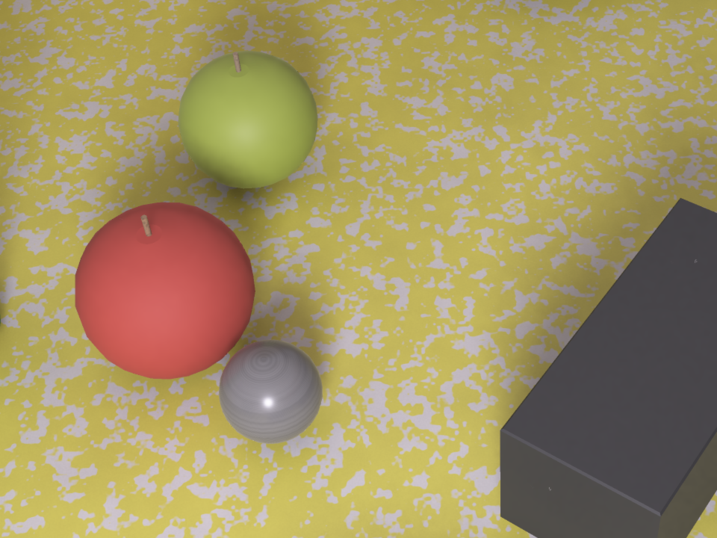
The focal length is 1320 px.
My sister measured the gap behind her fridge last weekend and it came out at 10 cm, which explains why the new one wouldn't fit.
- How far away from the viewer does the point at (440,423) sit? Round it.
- 55 cm
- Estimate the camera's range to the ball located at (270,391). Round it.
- 52 cm
